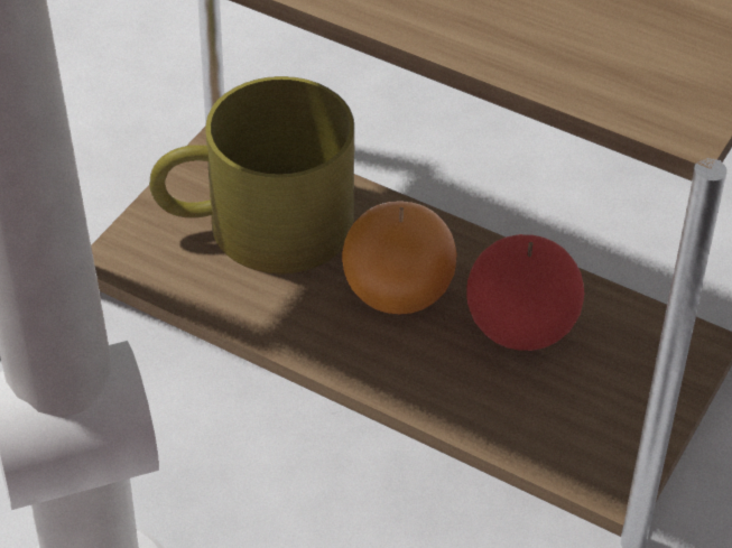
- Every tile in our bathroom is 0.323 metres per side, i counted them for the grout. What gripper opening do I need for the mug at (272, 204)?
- 0.113 metres
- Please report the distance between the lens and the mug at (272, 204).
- 1.073 metres
